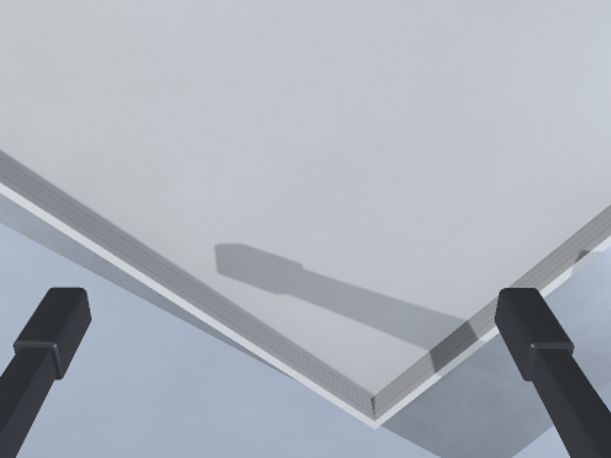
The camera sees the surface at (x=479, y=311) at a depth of 223 mm.
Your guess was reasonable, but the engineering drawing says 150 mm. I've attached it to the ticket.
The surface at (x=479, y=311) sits 150 mm from the camera.
